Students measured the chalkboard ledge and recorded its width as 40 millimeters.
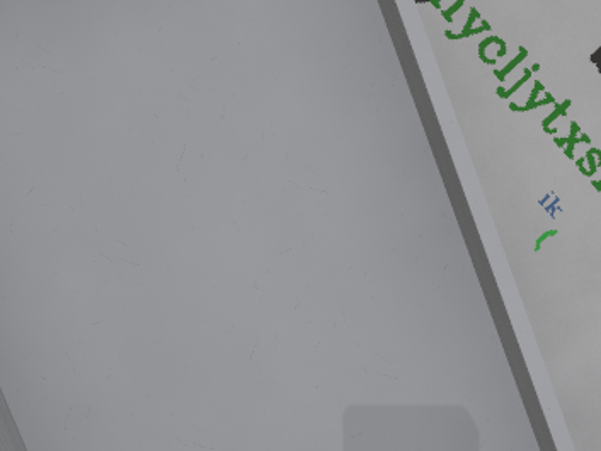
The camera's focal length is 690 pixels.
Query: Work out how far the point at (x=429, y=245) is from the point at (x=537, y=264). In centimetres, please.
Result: 4 cm
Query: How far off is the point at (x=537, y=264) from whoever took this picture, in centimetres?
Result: 24.8 cm
